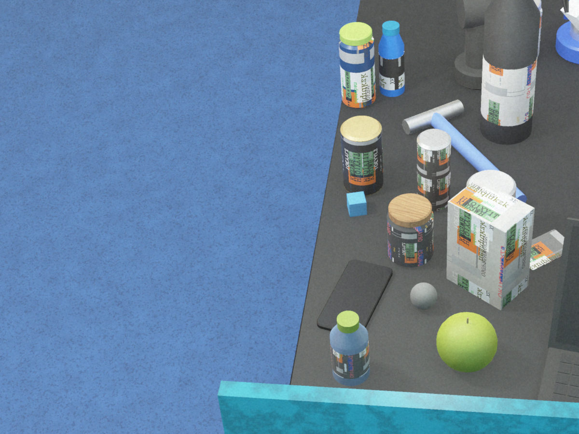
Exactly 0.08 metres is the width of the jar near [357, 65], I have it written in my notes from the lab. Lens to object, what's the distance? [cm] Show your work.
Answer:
True span = 8.0 cm (given)
Edges: (340, 66), (374, 64)
Apparent span = √((374 - 340)² + (66 - 64)²) = 34 px
Focal length ≈ 1170 px
Distance from the camera = focal length · true span / apparent span = 1170 · 8.0 / 34 = 275.3 cm
